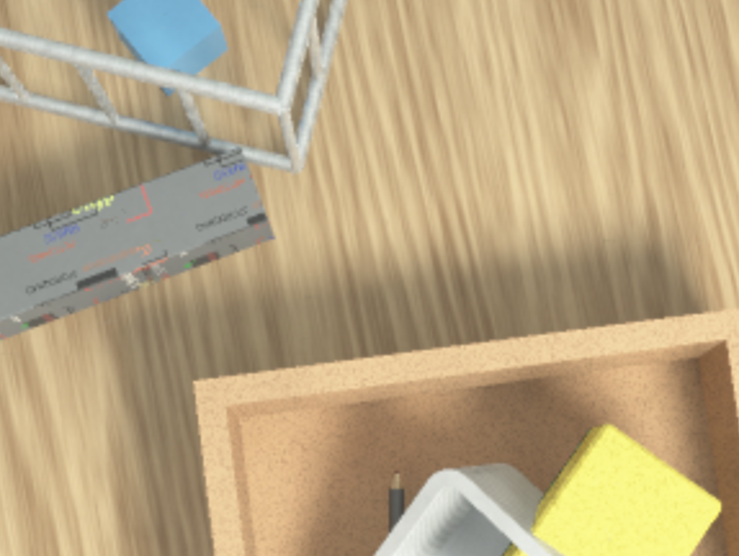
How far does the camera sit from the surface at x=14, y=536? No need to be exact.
85 cm.
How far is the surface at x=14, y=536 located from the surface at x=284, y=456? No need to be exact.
14 cm.
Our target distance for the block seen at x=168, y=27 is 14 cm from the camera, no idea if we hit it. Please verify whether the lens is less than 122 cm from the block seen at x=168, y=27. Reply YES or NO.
YES.
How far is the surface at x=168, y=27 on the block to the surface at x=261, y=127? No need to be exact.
7 cm.
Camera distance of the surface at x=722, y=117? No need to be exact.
88 cm.
